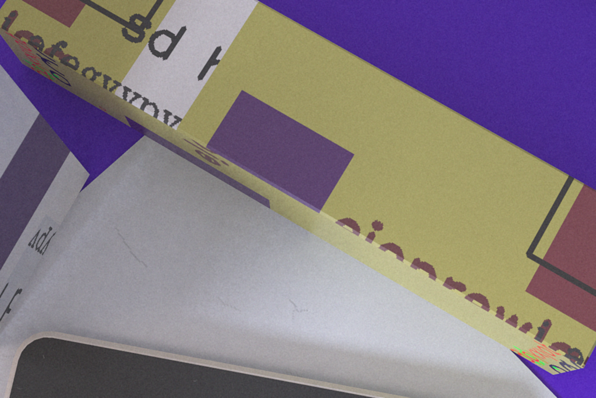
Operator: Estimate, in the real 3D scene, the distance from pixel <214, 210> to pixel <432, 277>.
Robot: ~7.7 centimetres
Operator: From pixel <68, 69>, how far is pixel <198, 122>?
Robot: ~4.2 centimetres
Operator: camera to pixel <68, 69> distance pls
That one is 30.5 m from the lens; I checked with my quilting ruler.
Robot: About 30.5 centimetres, going by the photo. Is 30.5 m a typo?
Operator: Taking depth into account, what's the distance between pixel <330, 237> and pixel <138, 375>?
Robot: ~7 centimetres
